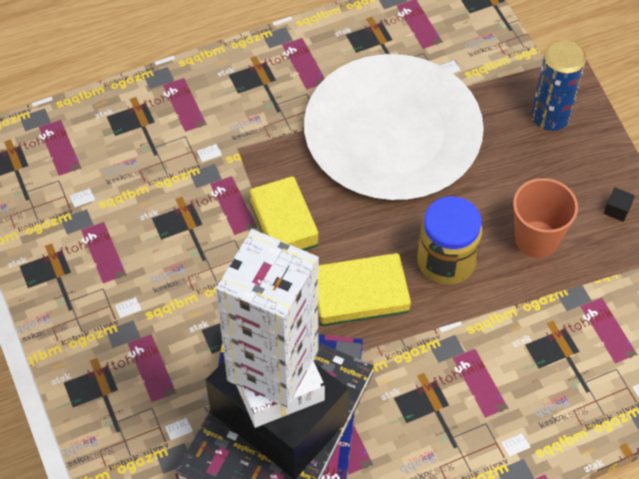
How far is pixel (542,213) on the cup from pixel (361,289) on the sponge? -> 0.26 metres
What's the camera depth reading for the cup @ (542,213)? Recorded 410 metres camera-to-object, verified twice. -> I think there's been a mix-up: it looks like 1.74 metres, not 410 metres.
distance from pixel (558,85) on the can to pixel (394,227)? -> 0.28 metres
